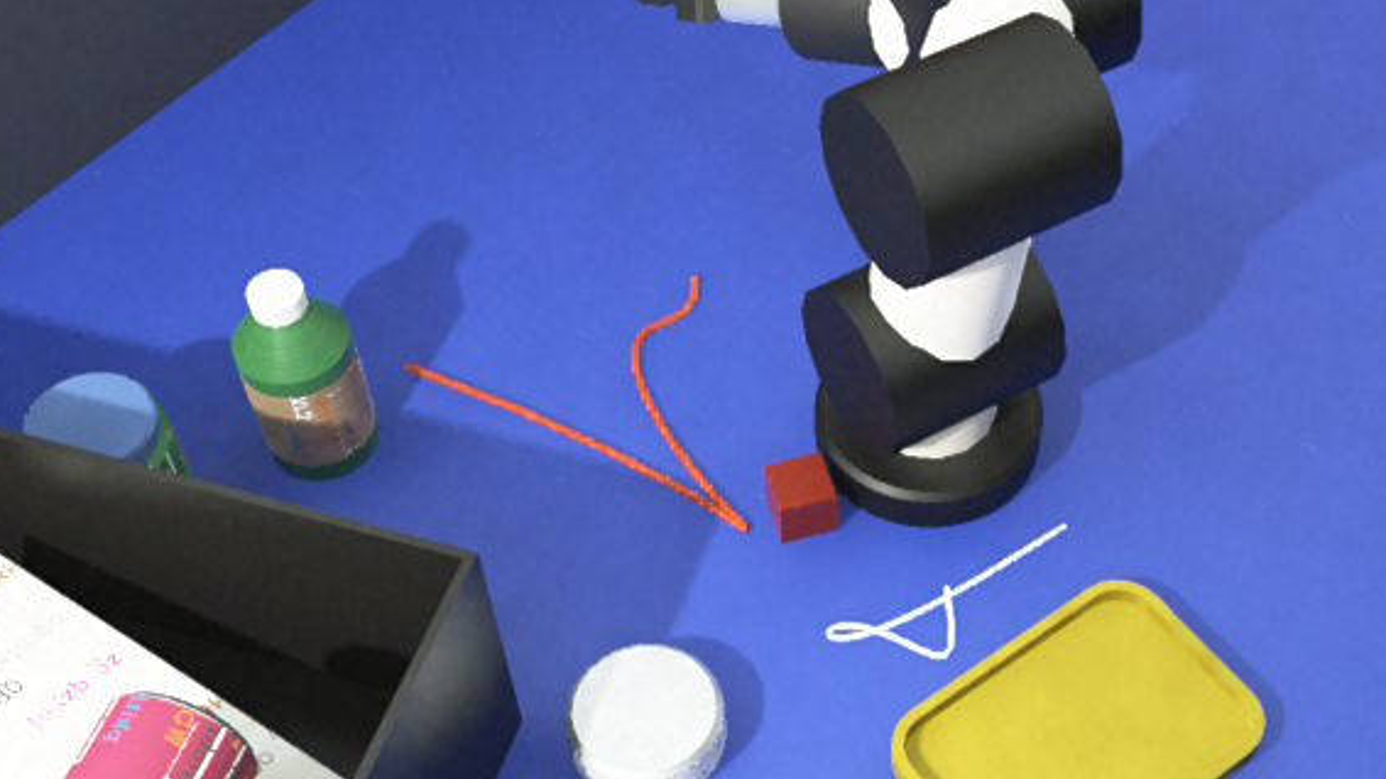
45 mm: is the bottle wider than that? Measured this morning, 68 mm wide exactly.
Yes.
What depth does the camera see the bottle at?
1241 mm.
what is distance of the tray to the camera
1228 mm.
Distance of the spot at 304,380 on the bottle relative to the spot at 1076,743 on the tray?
512 mm.
